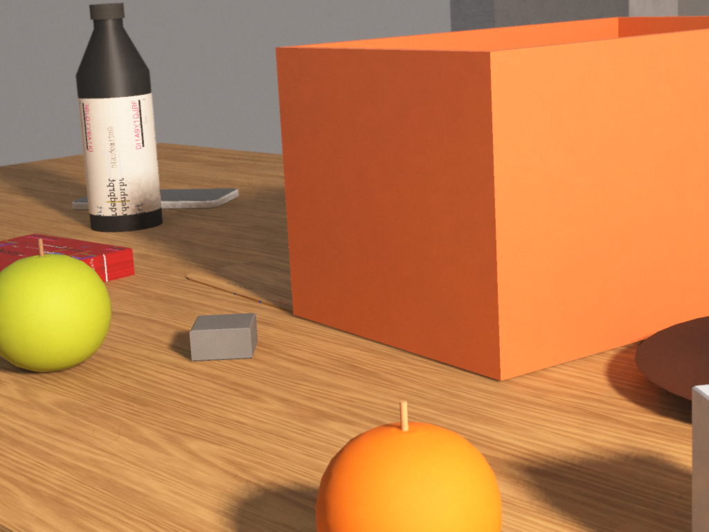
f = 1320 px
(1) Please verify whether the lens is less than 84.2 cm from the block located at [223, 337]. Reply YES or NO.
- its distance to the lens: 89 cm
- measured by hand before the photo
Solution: NO
